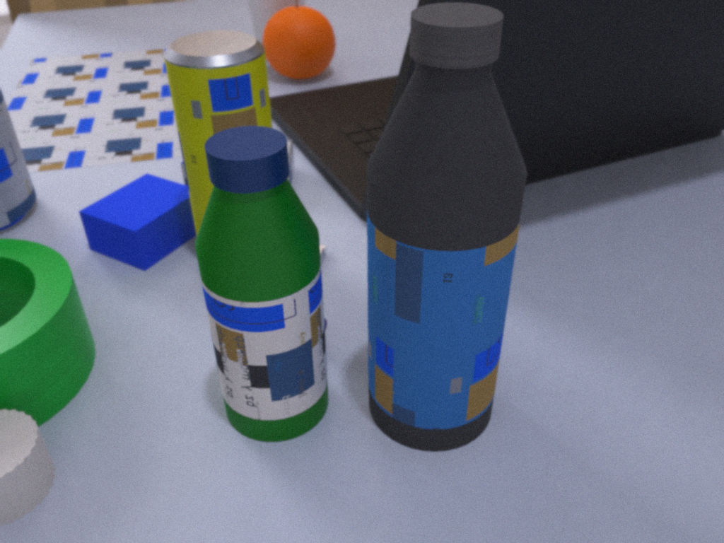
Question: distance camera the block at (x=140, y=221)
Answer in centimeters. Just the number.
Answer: 40.8

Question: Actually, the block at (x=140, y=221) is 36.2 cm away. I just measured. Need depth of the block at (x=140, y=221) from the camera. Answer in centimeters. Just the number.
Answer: 36.2

